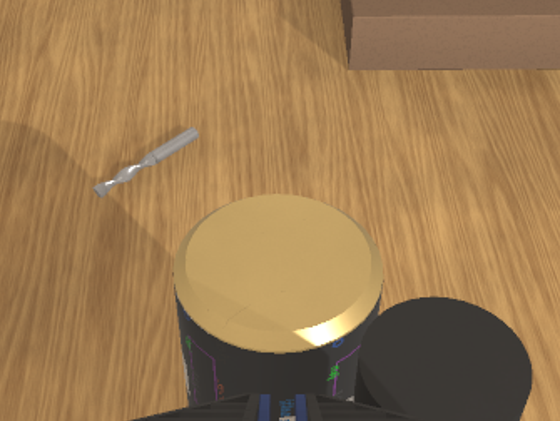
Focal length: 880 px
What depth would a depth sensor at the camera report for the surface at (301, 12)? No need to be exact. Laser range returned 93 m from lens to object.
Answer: About 0.6 m, going by the photo. Is 93 m a typo?
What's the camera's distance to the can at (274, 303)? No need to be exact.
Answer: About 0.26 m.
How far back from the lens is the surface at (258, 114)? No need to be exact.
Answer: Somewhere near 0.52 m.
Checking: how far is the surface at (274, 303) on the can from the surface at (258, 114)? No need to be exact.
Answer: 0.27 m or so.
